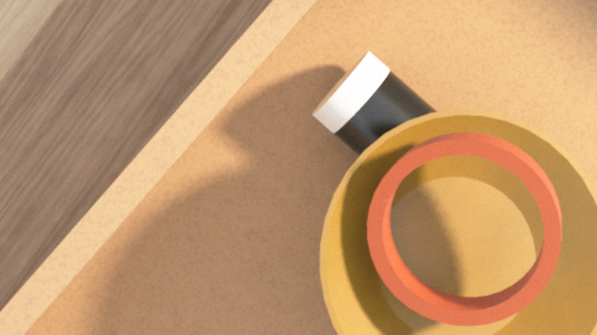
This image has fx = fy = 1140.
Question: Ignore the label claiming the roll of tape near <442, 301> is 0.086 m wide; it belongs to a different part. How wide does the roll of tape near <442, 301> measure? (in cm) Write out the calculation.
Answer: Distance ≈ 54.3 cm
Edge pixels: (367, 229), (561, 229)
Apparent size = 561 - 367 = 194 px
Real size = distance × apparent size / focal length = 54.3 × 194 / 1140 = 9.2 cm
